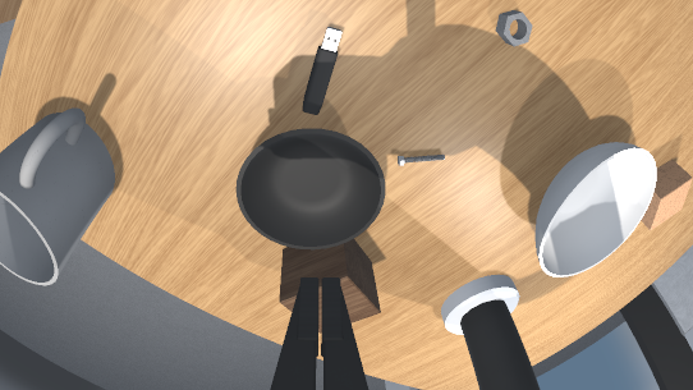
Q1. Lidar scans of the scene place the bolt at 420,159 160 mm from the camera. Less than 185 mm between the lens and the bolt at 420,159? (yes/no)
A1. yes

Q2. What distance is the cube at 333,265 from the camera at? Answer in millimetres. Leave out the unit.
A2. 162

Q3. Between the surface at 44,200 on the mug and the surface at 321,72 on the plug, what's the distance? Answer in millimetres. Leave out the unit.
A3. 130

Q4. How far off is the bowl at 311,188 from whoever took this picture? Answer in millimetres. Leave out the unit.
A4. 165

